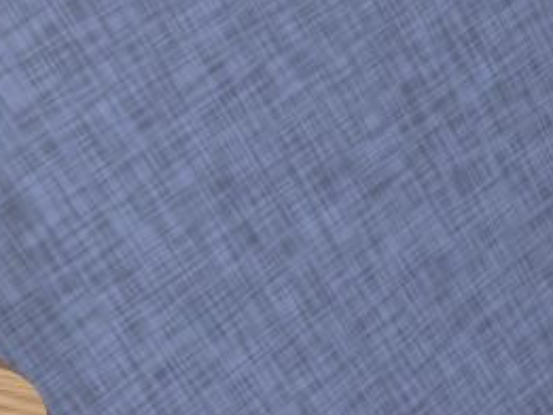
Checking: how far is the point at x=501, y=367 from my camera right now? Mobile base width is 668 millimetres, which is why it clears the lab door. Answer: 441 millimetres.
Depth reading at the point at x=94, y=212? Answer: 364 millimetres.
